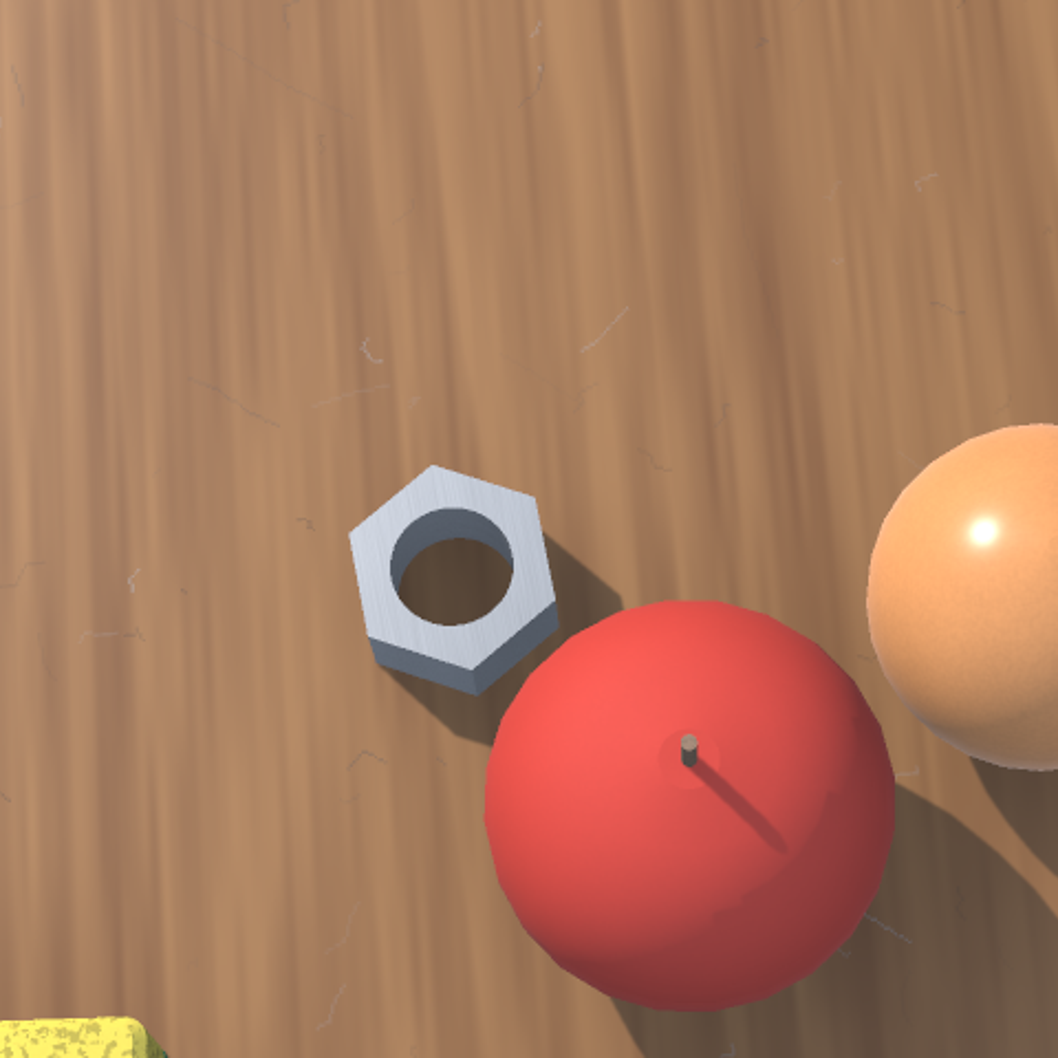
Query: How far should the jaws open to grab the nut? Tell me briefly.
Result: 3.2 cm
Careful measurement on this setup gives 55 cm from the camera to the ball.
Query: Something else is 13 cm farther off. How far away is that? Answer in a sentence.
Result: It works out to 68 cm.
